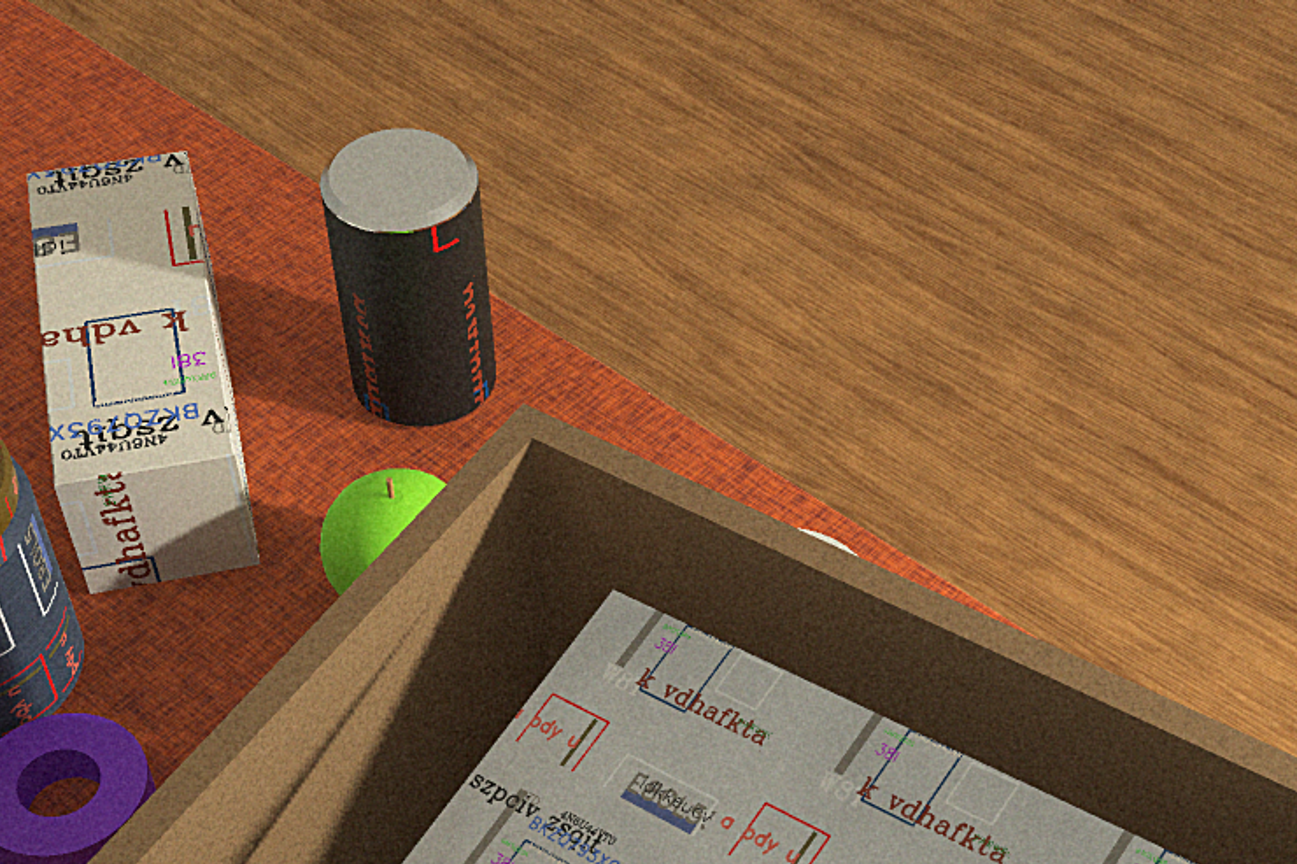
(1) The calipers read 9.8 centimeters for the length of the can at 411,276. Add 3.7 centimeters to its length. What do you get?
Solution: 13.5 centimeters
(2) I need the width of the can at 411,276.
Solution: 4.7 centimeters
